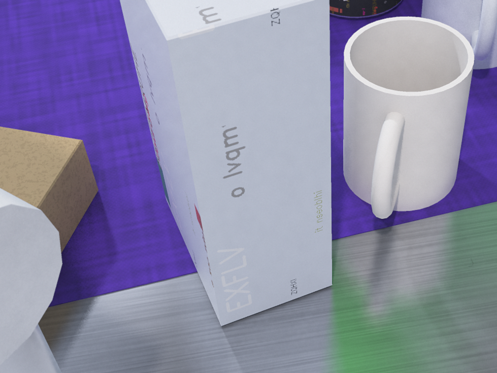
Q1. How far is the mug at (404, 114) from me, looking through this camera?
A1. The mug at (404, 114) is at a depth of 401 mm.

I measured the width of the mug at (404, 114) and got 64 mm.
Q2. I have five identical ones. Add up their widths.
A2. Going by the figure you gave, it's 320 mm.

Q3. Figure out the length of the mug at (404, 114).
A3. The span of the mug at (404, 114) along its longest direction is 106 mm.

